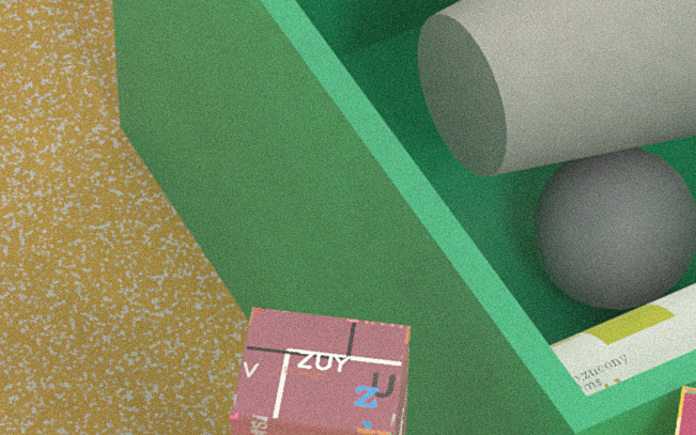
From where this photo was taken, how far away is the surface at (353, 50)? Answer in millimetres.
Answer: 1190 millimeters.
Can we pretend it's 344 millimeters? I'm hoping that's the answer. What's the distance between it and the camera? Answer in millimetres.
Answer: 1190 millimeters.
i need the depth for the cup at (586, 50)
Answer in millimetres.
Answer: 1043 millimeters.
